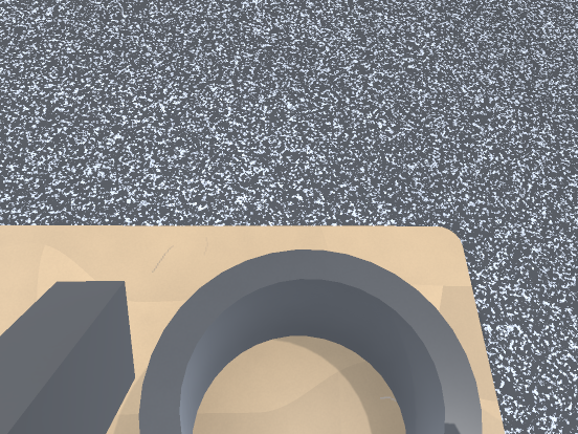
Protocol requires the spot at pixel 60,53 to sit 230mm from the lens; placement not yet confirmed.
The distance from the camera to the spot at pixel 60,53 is 310mm.
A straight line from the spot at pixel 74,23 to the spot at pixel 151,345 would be 188mm long.
